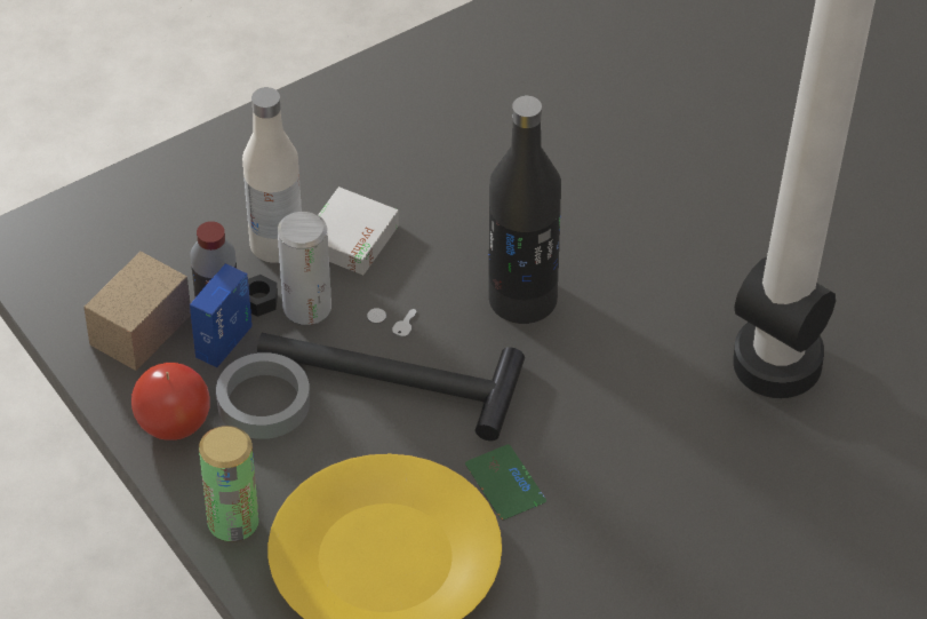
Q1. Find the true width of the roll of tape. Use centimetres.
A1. That'd be about 10 cm.

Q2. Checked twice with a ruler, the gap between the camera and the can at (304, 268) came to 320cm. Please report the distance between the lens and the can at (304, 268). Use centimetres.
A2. That's given as 320 cm.

